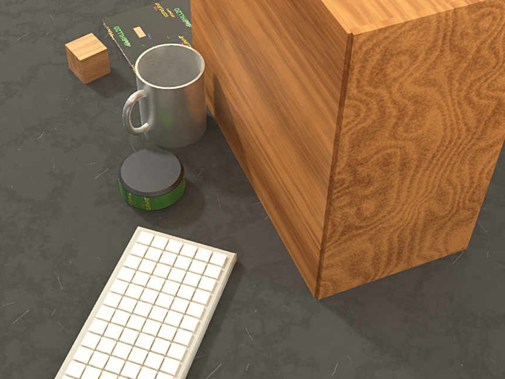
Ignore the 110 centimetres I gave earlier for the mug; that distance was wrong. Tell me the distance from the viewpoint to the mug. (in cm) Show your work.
True size ≈ 10.1 cm
Endpoints: (131, 95), (205, 95)
Size in the image = 205 - 131 = 74 px
Focal length ≈ 820 px
Distance = focal length * true size / size in the image = 820 * 10.1 / 74 = 111.9 cm
